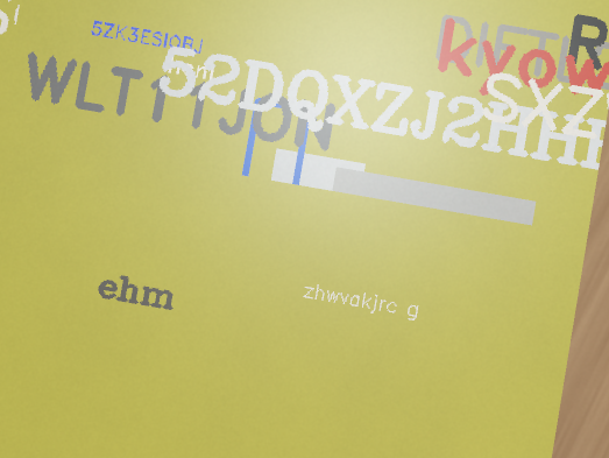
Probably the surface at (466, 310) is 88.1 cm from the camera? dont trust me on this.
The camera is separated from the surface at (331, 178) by 19.1 cm.
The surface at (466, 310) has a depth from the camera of 19.2 cm.
